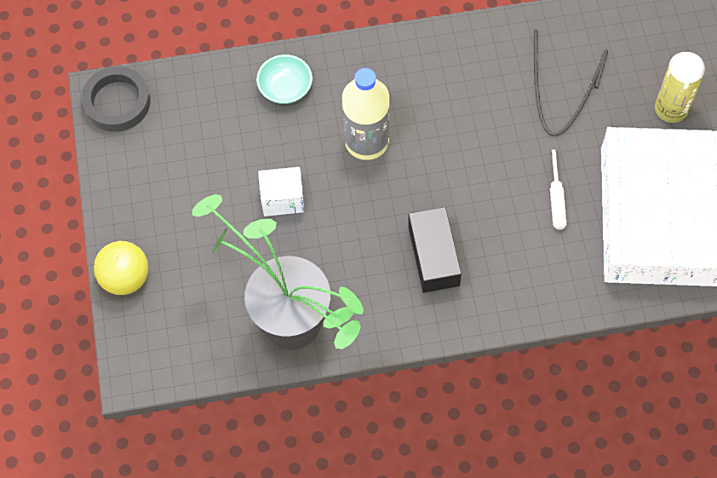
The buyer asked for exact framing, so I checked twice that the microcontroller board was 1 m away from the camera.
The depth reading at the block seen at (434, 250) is 2.08 m.
